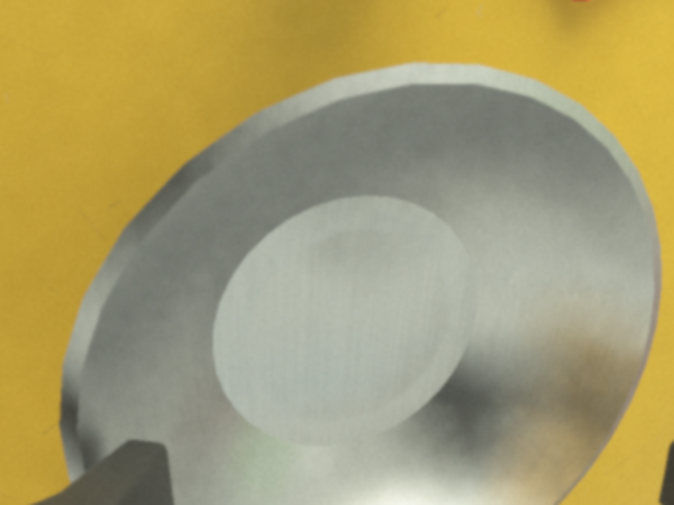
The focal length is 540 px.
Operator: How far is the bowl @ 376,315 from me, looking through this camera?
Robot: It's roughly 5 inches from the lens.
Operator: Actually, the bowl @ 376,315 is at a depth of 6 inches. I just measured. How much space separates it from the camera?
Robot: It's 6 inches.
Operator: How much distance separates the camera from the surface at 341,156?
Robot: 5 inches from the camera.
